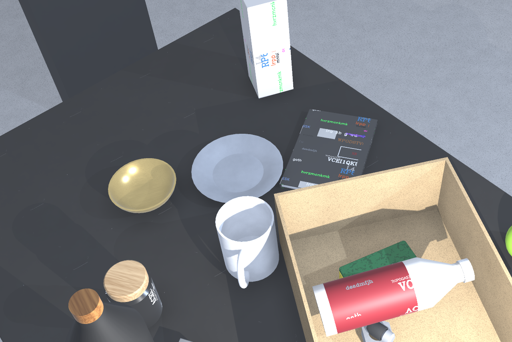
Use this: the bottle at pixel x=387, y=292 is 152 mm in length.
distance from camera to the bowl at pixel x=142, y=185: 827 mm.
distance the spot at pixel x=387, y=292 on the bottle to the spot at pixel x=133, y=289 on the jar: 246 mm.
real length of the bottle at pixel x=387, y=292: 152 mm.
